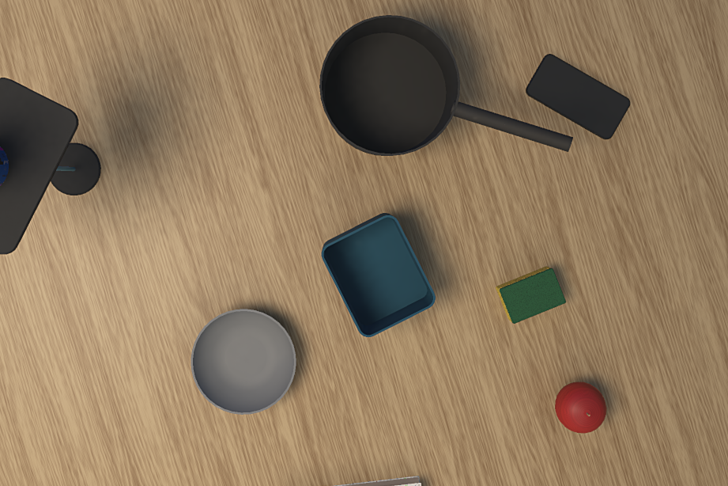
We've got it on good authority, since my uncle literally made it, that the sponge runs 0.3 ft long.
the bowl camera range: 4.4 ft
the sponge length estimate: 0.3 ft
